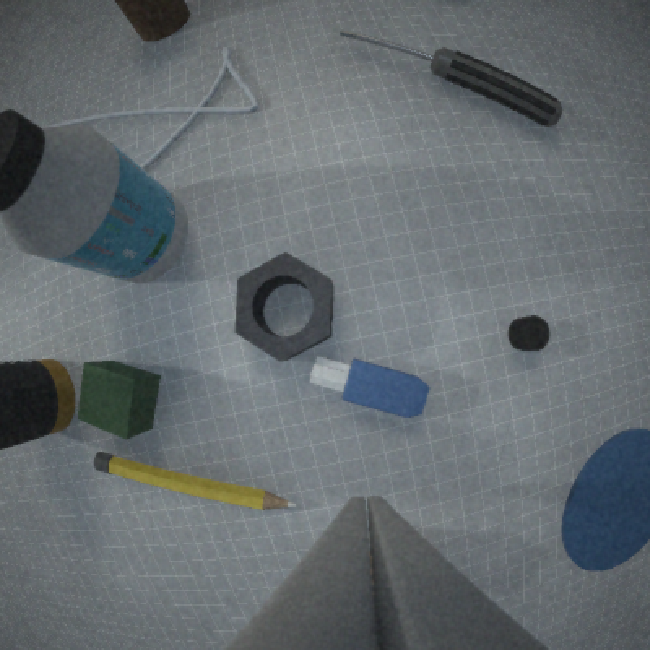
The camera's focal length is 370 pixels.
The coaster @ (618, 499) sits 14.2 centimetres from the camera.
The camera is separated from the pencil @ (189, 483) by 15.4 centimetres.
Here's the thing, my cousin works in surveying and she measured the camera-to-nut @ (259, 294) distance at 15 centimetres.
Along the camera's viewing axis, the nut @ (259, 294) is 15 centimetres out.
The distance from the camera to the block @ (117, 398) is 14.2 centimetres.
